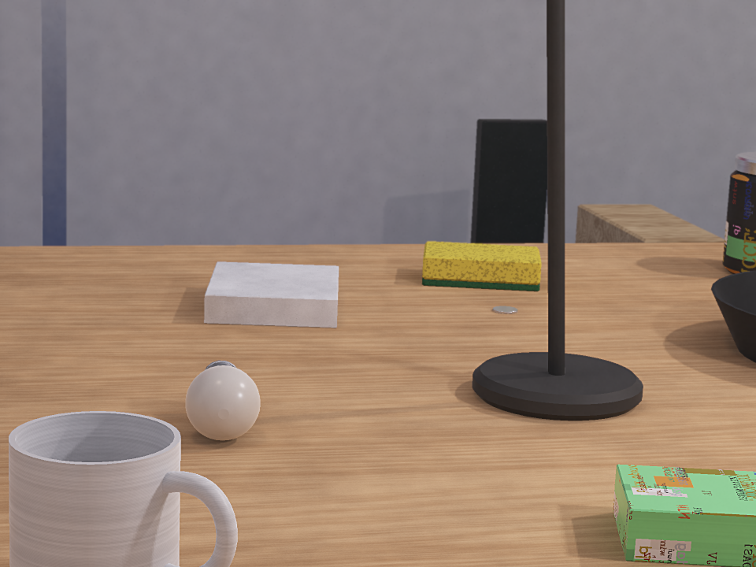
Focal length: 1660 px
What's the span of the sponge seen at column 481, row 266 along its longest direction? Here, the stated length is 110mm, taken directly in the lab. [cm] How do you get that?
True size = 11.0 cm (as stated)
No estimate is needed, so the answer is 11.0 cm.
